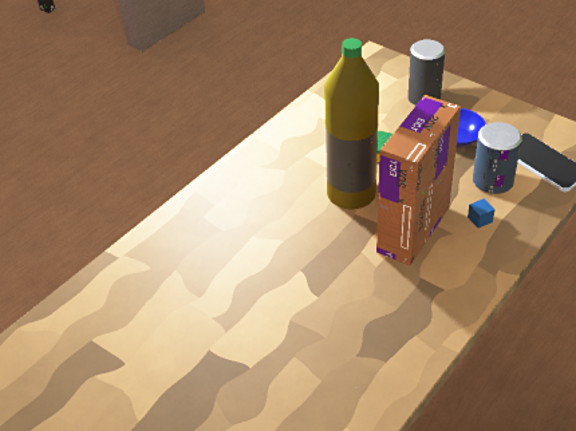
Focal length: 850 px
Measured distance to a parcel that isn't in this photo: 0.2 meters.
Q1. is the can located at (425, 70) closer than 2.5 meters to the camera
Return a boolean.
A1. True

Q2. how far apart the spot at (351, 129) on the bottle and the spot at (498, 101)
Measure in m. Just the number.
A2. 0.5

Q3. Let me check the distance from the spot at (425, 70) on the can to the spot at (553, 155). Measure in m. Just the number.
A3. 0.3

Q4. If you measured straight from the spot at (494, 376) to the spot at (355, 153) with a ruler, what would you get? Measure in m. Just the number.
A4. 1.1

